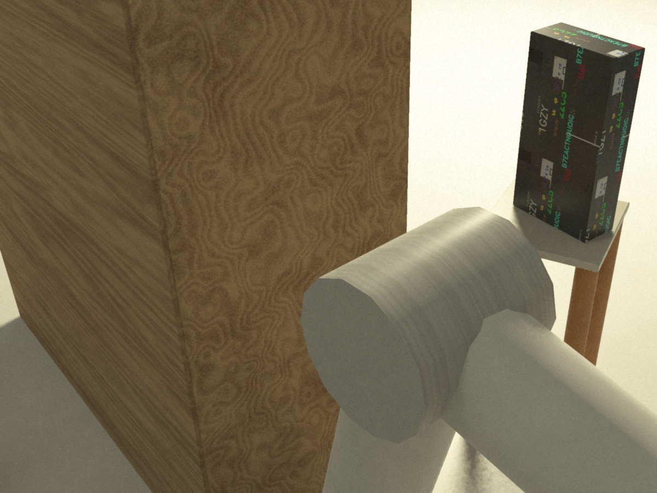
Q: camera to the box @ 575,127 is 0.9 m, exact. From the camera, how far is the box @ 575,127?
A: 0.9 m
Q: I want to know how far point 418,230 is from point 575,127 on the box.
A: about 0.45 m
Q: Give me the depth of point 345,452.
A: about 0.591 m
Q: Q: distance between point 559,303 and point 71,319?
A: about 0.777 m
